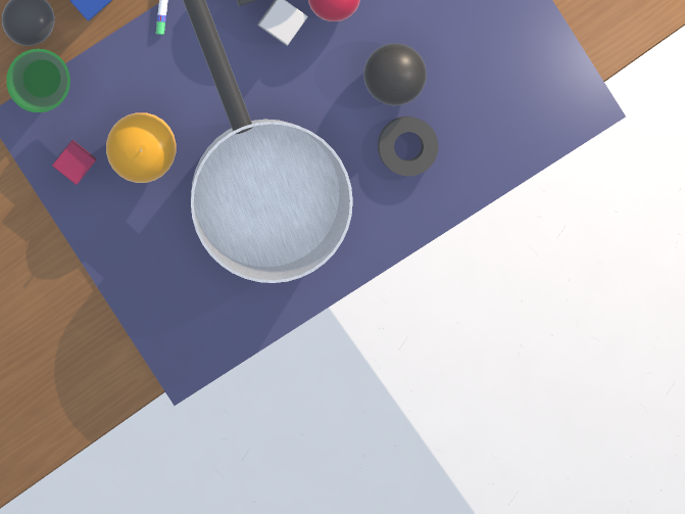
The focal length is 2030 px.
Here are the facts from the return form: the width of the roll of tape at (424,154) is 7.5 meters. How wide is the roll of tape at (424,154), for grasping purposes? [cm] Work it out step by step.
7.5 meters can't be right, so I'll go by the picture.
Distance from the camera ≈ 220.6 cm
Edge pixels: (378, 146), (437, 146)
Size in pixels = 437 - 378 = 59 px
Physical size = distance from the camera × size in pixels / focal length = 220.6 × 59 / 2030 = 6.4 cm
